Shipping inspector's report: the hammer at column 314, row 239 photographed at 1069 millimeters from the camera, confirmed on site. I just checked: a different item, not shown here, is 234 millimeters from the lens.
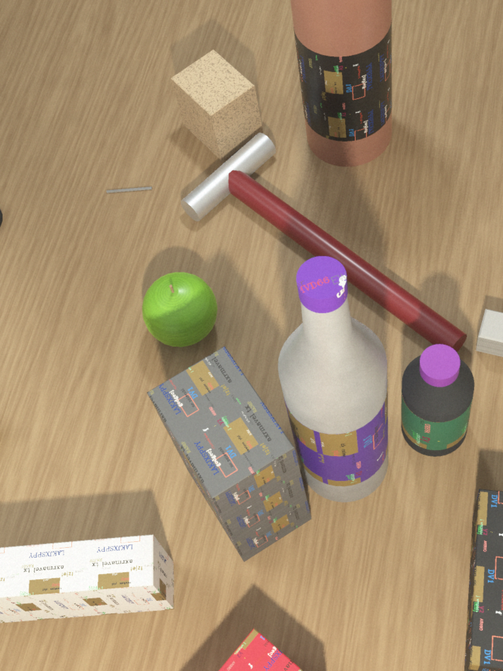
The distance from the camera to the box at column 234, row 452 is 789 millimeters.
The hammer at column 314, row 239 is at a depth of 1069 millimeters.
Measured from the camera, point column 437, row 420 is 885 millimeters away.
